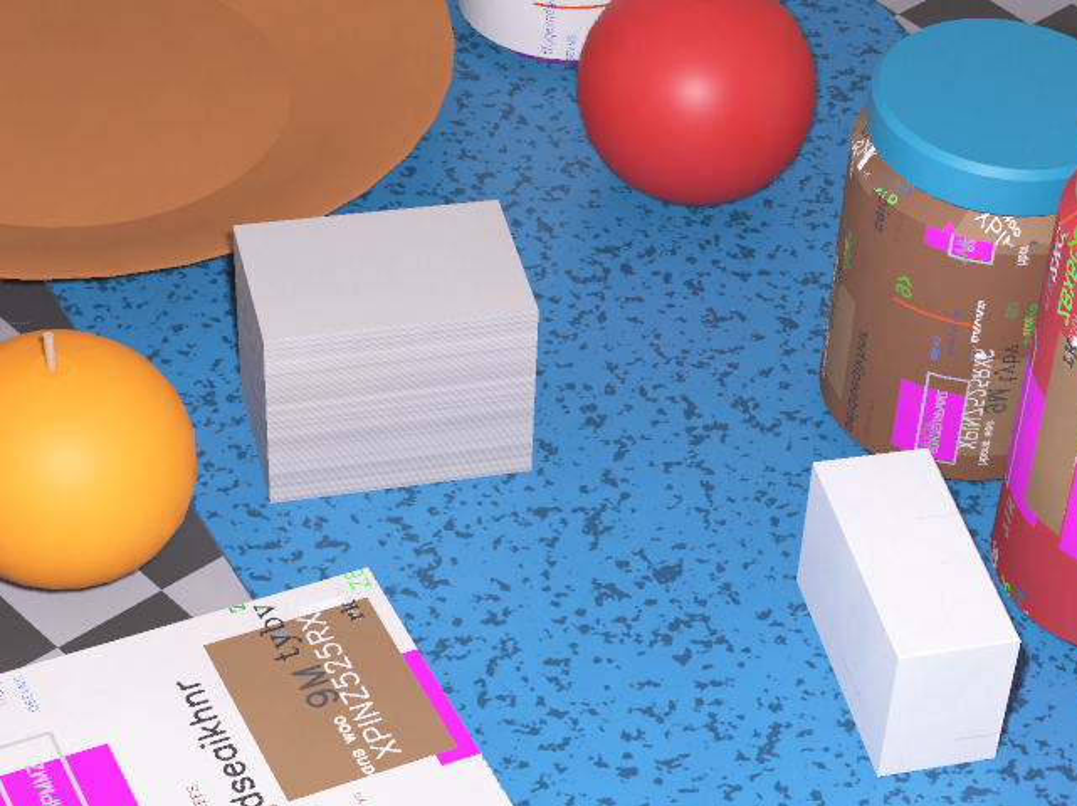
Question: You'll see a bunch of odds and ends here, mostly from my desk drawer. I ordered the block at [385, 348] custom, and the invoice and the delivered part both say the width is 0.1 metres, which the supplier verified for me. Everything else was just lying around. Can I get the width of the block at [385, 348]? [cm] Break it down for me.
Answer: Physical span ≈ 10.0 cm (given)
So the width is 10.0 cm.
